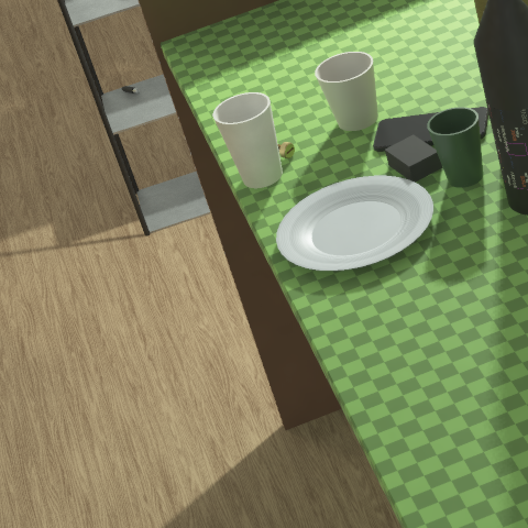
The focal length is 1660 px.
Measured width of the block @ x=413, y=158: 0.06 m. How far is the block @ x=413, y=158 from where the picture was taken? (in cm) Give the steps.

Physical size ~ 6.0 cm (from the question)
Edges: (394, 168), (433, 148)
Size in pixels = sqrt((433 - 394)**2 + (168 - 148)**2) = 44 px
Distance from the camera = focal length * physical size / size in pixels = 1660 * 6.0 / 44 = 226.4 cm
